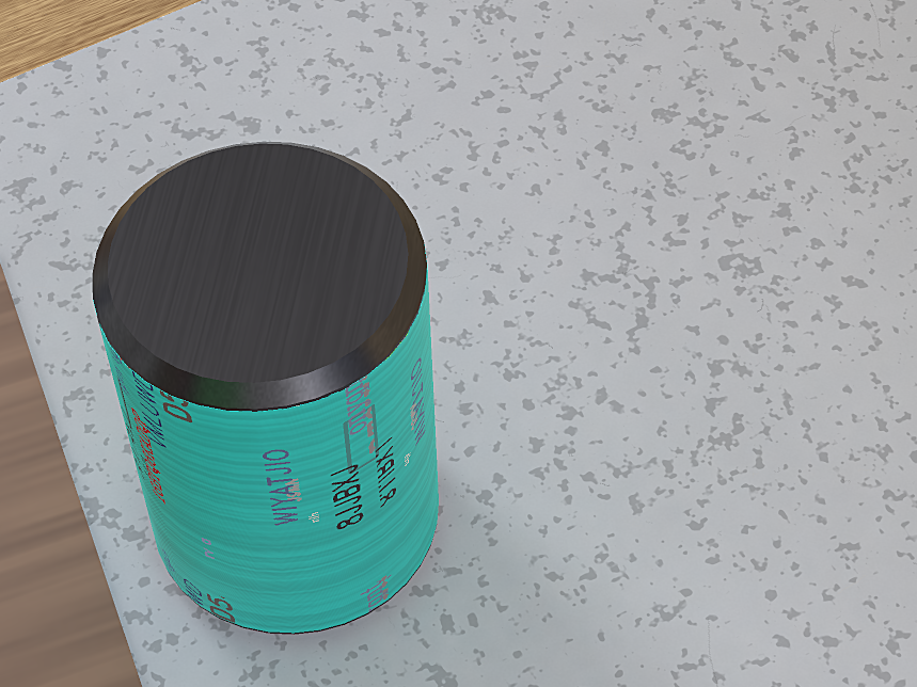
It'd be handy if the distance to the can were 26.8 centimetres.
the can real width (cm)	7.1
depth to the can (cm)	46.8
